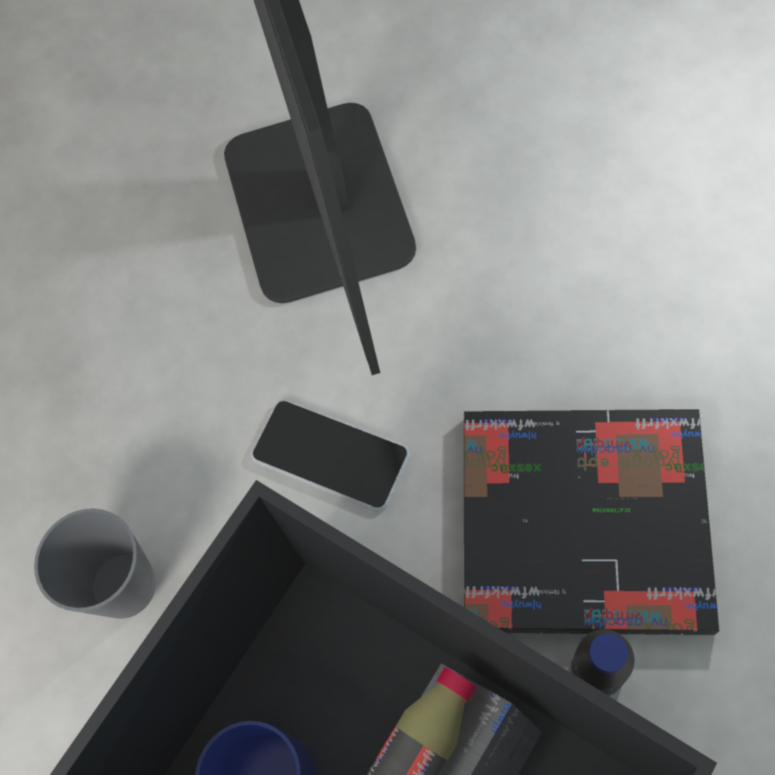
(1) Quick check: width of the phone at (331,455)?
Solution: about 7 cm
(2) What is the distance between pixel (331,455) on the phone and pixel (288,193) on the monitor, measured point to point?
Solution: about 31 cm
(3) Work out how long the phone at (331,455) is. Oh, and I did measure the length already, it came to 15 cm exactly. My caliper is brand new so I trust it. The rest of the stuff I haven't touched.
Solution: 15 cm
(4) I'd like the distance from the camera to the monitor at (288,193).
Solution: about 120 cm
